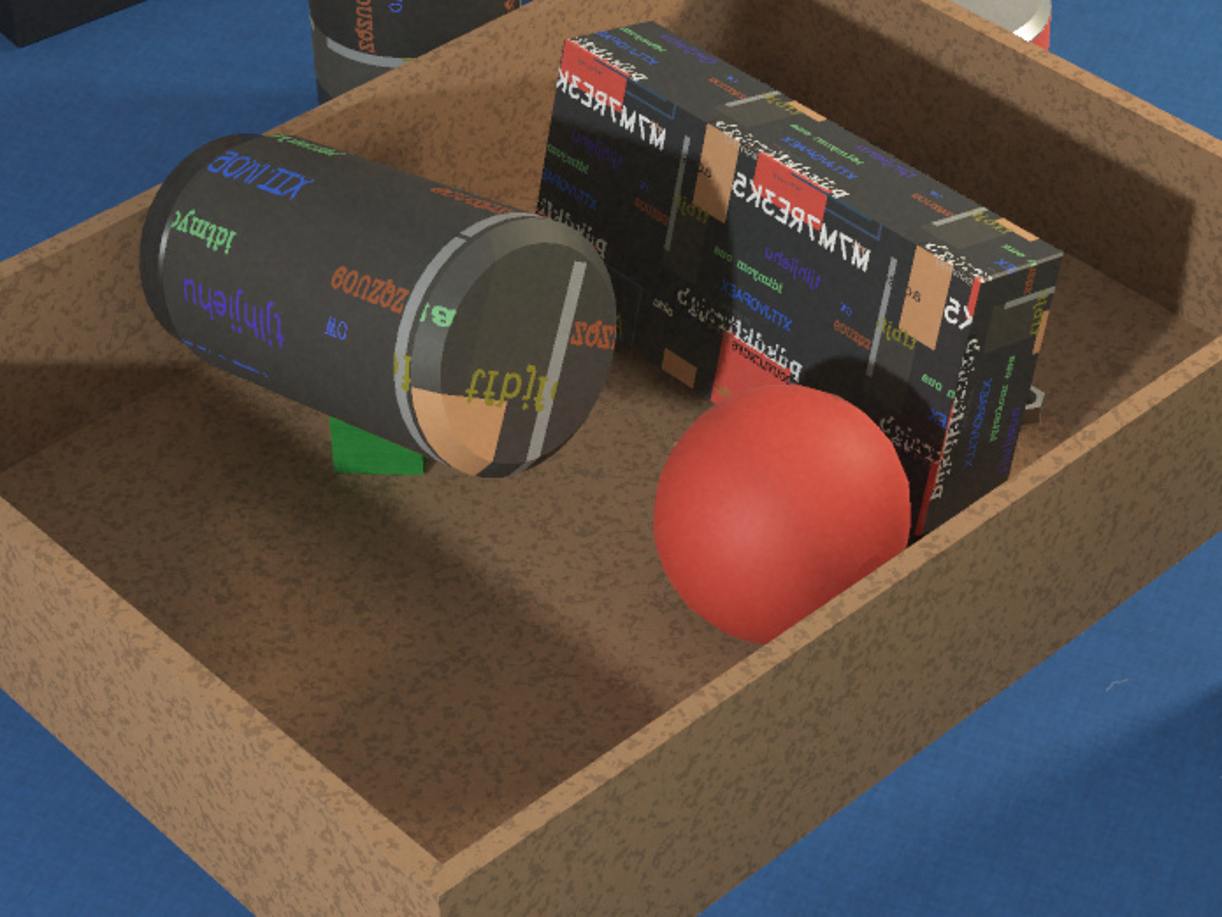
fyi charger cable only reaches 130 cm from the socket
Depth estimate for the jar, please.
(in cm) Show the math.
Real size ≈ 7.5 cm
Edges: (336, 417), (416, 177)
Size in the image = √((416 - 336)² + (417 - 177)²) = 253 px
Focal length ≈ 3210 px
Distance = focal length × real size / size in the image = 3210 × 7.5 / 253 = 95.2 cm
